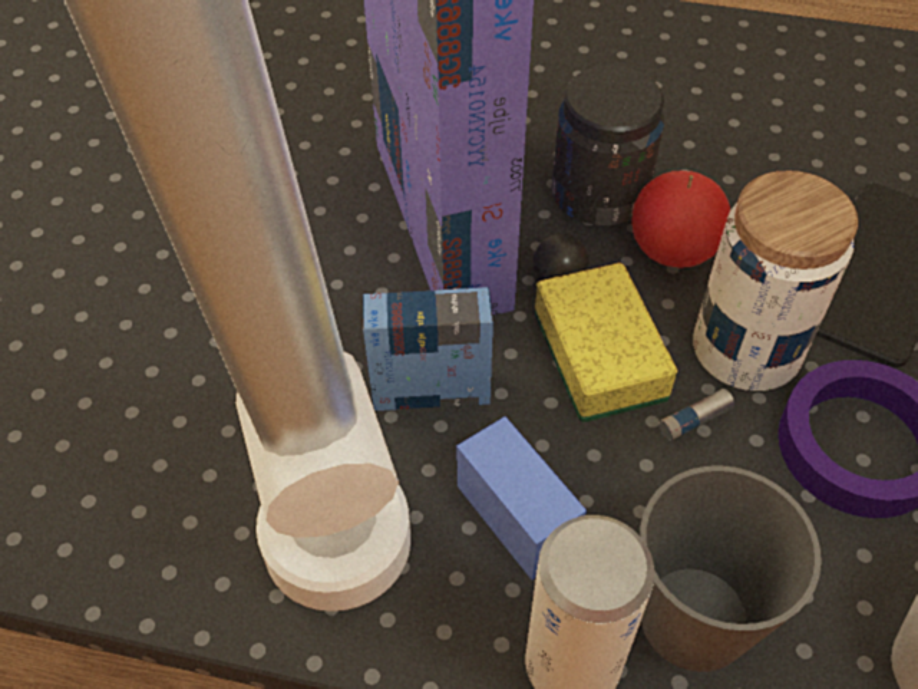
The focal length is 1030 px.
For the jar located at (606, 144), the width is 2.8 inches.
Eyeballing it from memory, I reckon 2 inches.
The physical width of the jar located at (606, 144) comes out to 2.8 inches.
